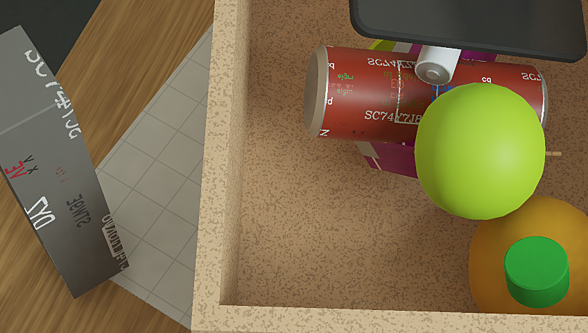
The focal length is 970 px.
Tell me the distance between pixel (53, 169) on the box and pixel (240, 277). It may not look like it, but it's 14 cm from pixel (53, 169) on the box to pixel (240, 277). 14 cm
